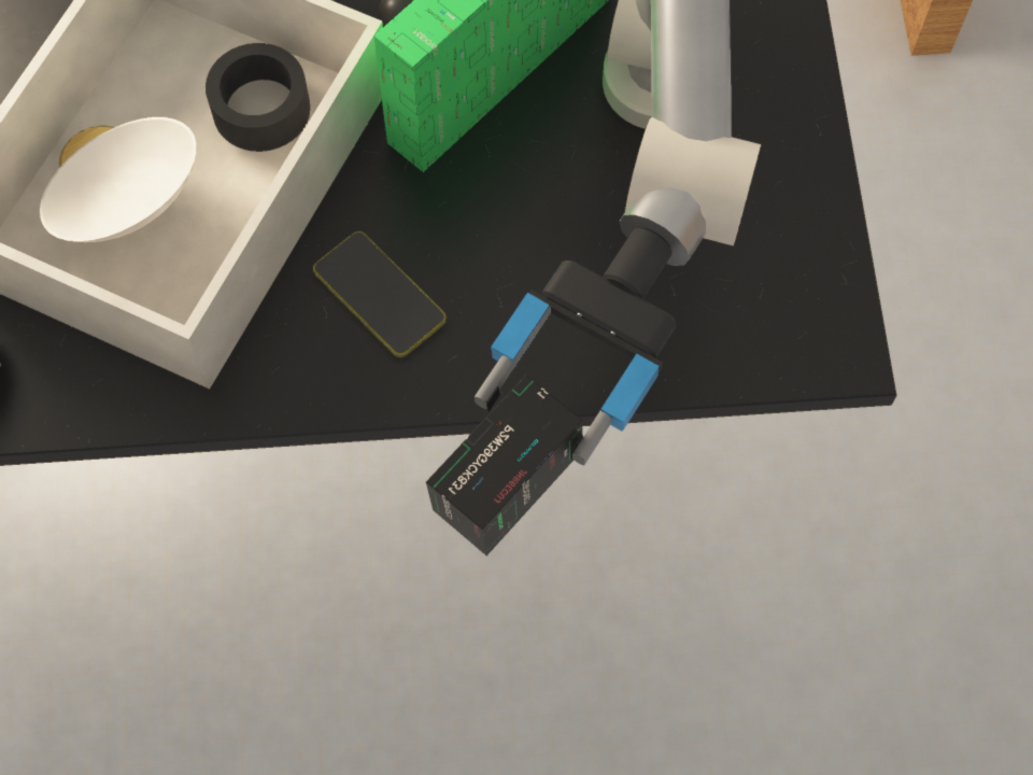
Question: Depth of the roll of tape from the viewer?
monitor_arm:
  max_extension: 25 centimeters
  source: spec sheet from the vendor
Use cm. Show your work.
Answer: True size ≈ 10.4 cm
Opposite edges: (209, 109), (305, 85)
Size in pixels = sqrt((305 - 209)^2 + (109 - 85)^2) = 99 px
Focal length ≈ 1680 px
Distance = focal length * true size / size in pixels = 1680 * 10.4 / 99 = 176.5 cm
